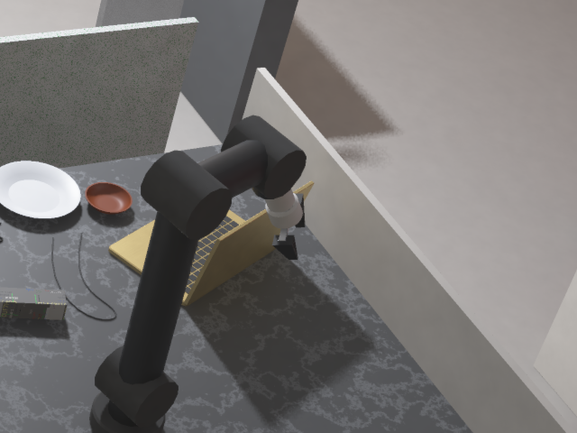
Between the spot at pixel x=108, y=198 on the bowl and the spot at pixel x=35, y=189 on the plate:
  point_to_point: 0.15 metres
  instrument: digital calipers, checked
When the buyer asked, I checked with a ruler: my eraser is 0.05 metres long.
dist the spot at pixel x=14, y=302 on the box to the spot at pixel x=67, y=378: 0.18 metres.
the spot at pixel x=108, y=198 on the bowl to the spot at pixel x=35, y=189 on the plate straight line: 0.15 metres.
